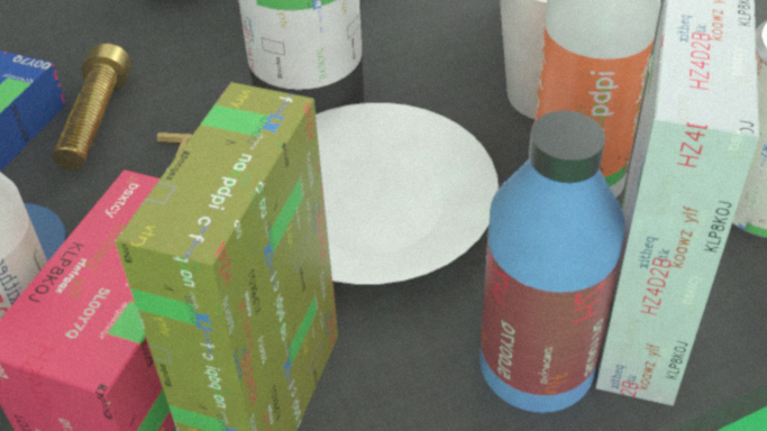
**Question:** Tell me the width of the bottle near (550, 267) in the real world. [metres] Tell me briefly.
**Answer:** 0.057 m, roughly.

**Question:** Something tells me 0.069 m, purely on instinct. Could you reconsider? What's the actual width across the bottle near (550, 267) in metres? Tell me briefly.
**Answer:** Somewhere near 0.057 m.

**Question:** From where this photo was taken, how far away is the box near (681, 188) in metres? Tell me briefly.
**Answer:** Maybe 0.358 m.

